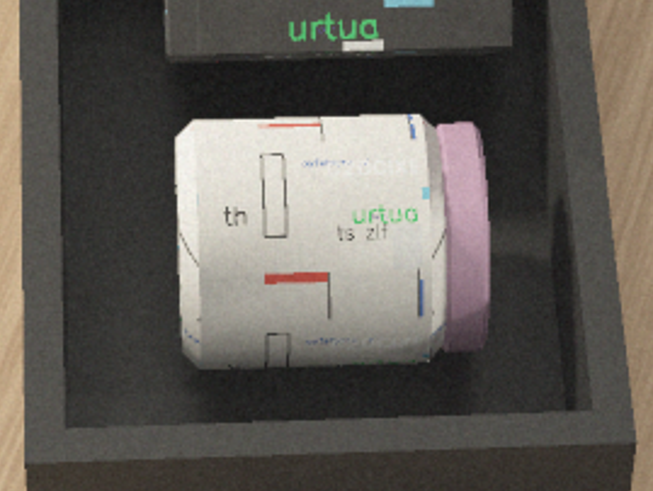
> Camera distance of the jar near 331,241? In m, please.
1.43 m.
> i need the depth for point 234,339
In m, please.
1.44 m.
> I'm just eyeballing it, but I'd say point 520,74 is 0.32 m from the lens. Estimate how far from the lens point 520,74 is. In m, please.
1.57 m.
